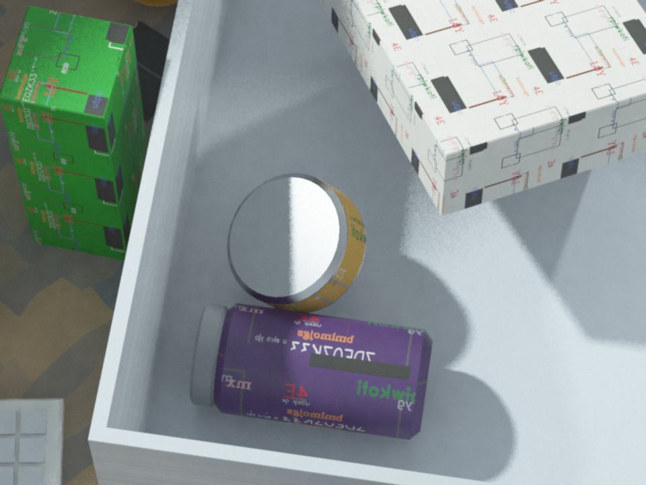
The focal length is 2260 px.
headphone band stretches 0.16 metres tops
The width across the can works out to 0.09 metres.
